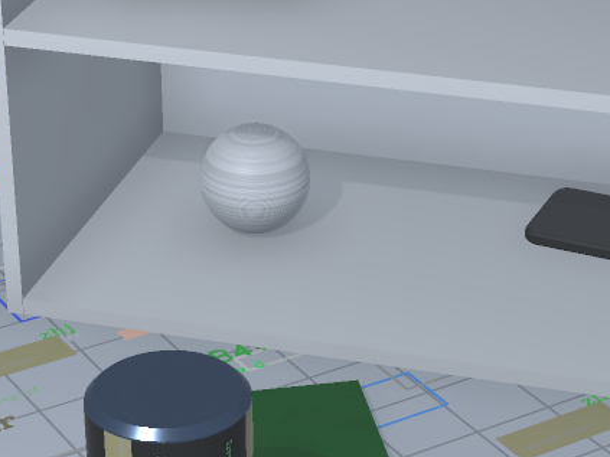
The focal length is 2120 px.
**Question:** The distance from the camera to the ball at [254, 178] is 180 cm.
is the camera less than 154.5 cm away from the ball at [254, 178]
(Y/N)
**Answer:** N

